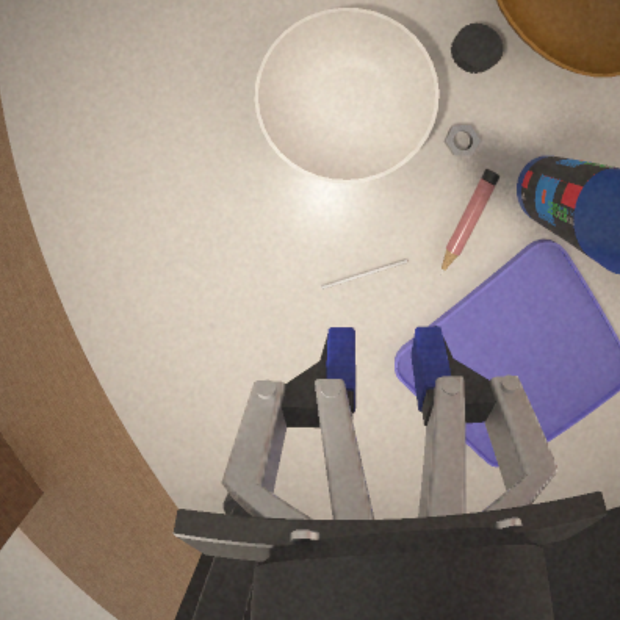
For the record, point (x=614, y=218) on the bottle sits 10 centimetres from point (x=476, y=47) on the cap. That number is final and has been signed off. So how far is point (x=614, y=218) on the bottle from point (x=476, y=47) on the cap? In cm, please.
10 centimeters
